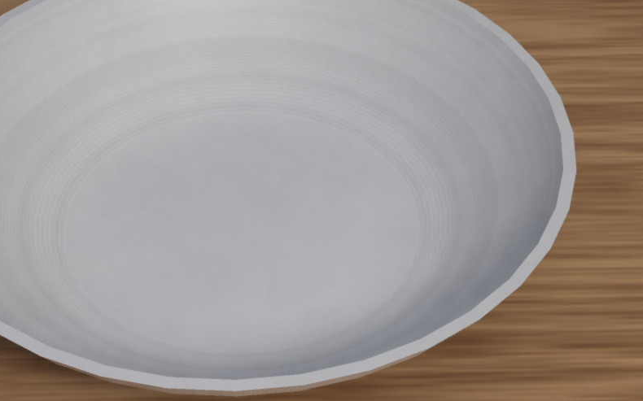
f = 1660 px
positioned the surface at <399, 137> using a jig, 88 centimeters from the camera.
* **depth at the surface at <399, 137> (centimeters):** 88
